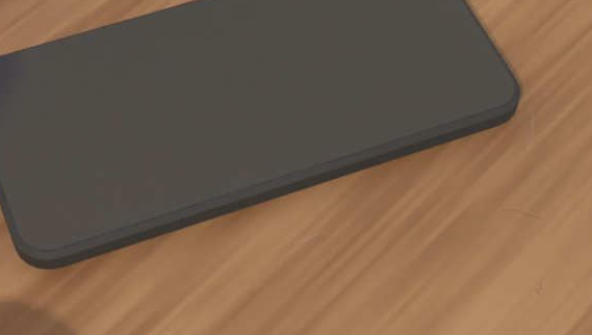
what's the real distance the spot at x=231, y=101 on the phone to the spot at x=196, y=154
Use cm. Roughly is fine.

About 2 cm apart.

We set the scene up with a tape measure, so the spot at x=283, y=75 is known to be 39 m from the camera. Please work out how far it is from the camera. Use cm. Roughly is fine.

About 39 cm, going by the photo. Is 39 m a typo?

